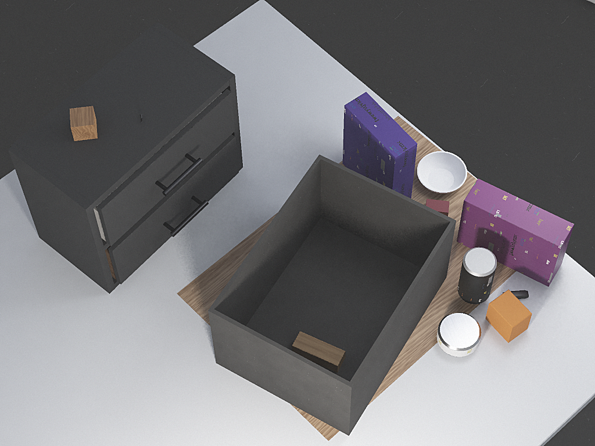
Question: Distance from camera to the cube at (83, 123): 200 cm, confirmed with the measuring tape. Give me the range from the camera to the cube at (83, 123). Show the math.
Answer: Depth = 200.0 cm (from the question)
There's nothing to calculate: the depth is 200.0 cm.
